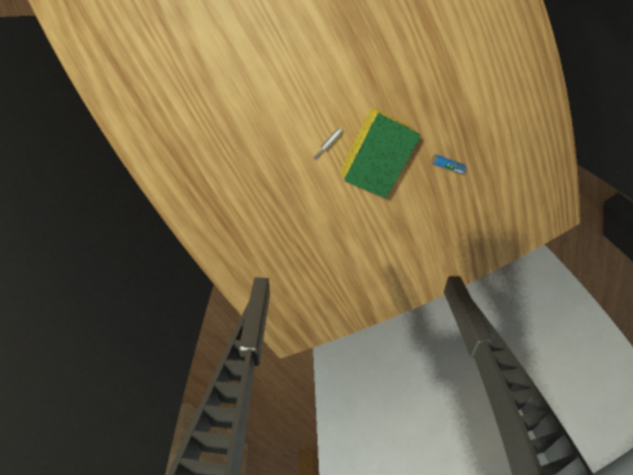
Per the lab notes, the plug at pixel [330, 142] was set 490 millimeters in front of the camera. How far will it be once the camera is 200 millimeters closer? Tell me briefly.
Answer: Going by the figure you gave, it's 290 millimeters.
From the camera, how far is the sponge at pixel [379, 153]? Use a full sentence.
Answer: The sponge at pixel [379, 153] has a depth from the camera of 465 millimeters.
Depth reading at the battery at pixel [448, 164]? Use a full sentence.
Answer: The battery at pixel [448, 164] is at a depth of 511 millimeters.
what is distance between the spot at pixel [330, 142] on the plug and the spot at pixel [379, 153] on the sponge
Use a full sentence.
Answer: Taking depth into account, the spot at pixel [330, 142] on the plug and the spot at pixel [379, 153] on the sponge are 76 millimeters apart.
